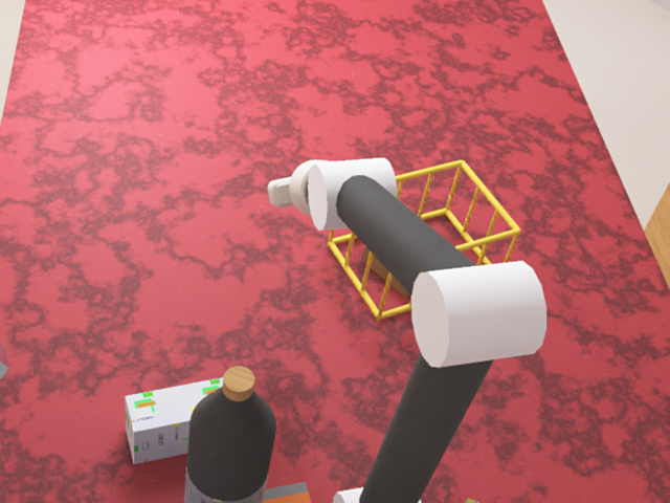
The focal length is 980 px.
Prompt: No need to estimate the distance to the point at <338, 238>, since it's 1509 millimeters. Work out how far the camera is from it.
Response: 1509 millimeters

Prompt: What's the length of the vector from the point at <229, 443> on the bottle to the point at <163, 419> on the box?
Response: 238 millimeters

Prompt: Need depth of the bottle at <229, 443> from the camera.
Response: 955 millimeters

